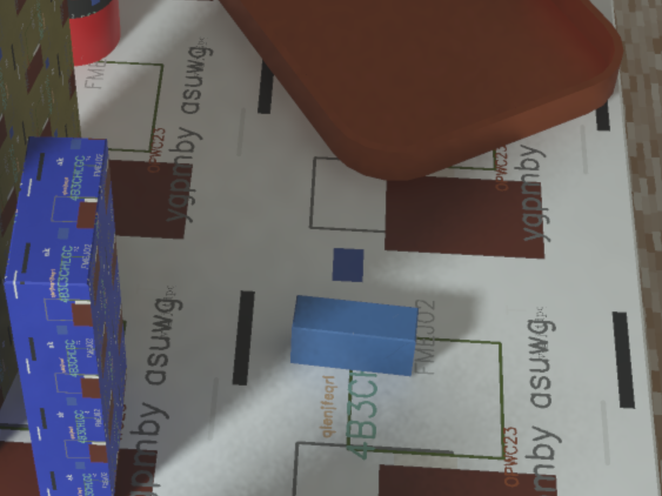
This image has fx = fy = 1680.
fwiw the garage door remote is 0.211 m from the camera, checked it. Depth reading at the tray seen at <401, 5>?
1.122 m

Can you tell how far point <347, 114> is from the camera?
1.054 m

